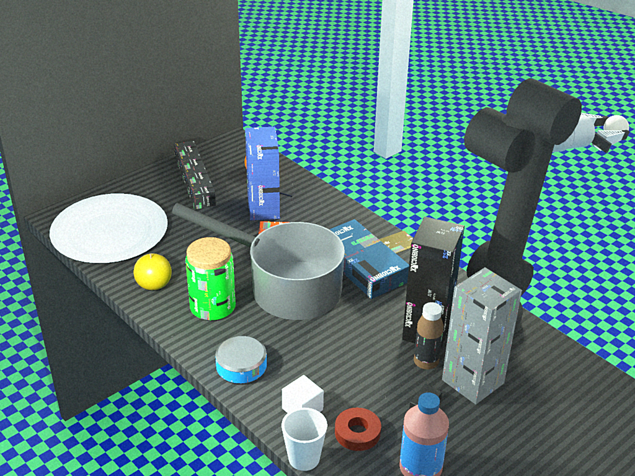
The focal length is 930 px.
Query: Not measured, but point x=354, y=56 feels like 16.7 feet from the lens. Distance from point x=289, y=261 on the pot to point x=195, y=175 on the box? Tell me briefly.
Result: 1.1 feet
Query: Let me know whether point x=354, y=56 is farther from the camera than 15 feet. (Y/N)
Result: N
